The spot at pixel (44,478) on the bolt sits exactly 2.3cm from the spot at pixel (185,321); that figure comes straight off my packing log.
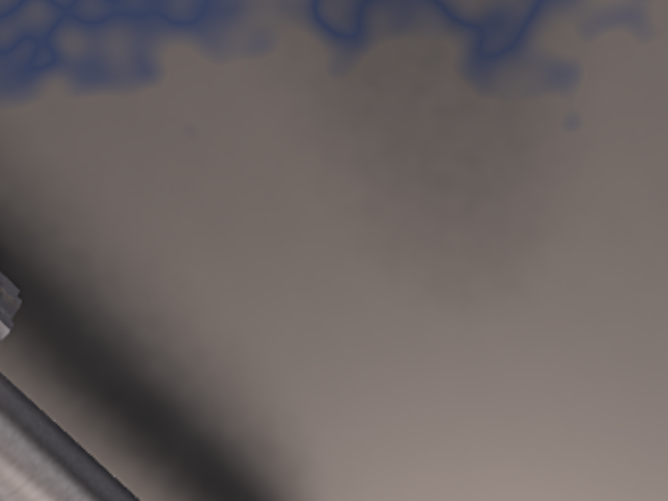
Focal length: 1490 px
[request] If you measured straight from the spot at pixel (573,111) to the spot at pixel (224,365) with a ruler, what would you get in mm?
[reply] 44 millimeters
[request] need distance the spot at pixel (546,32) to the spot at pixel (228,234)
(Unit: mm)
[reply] 37 millimeters
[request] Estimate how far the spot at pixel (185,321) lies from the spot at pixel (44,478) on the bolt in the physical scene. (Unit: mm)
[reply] 23 millimeters
